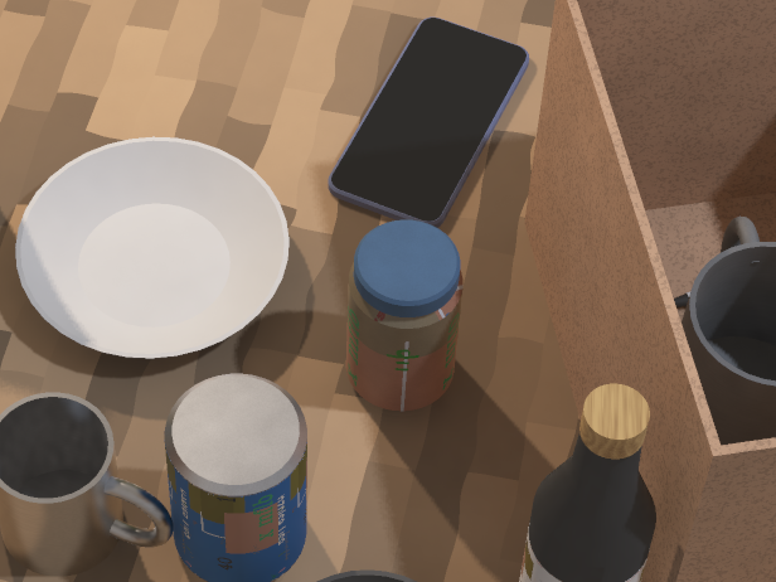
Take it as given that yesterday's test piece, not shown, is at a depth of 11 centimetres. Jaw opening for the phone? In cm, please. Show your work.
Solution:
Depth ≈ 140.5 cm
Edges: (378, 94), (482, 151)
Apparent size = √((482 - 378)² + (151 - 94)²) = 119 px
Focal length ≈ 2250 px
Physical size = depth × apparent size / focal length = 140.5 × 119 / 2250 = 7.4 cm
